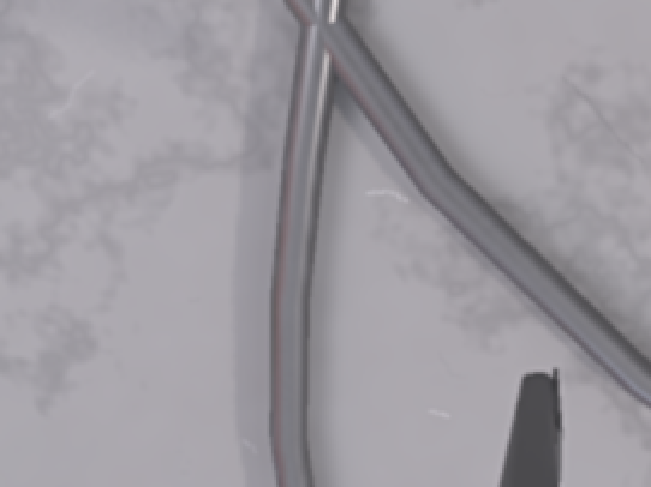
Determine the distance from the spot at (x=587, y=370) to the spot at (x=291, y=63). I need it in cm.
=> 7.3 cm
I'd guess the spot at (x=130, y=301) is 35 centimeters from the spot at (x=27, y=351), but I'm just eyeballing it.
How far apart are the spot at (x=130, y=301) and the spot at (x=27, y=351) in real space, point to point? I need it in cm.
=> 2.2 cm
